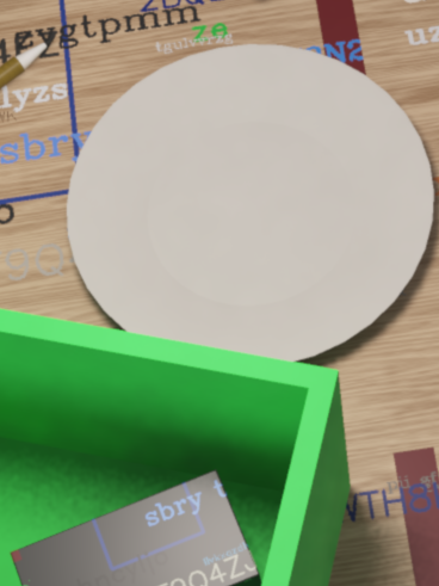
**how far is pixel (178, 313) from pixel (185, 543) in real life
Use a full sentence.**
Pixel (185, 543) and pixel (178, 313) are 183 millimetres apart.

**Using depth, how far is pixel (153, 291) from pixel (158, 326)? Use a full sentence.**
The vector from pixel (153, 291) to pixel (158, 326) has a length of 27 millimetres.

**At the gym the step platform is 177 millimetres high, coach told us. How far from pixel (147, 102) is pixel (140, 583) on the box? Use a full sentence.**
The Euclidean distance from pixel (140, 583) on the box to pixel (147, 102) measures 346 millimetres.

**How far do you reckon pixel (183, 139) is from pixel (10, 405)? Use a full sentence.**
A straight line from pixel (183, 139) to pixel (10, 405) would be 231 millimetres long.

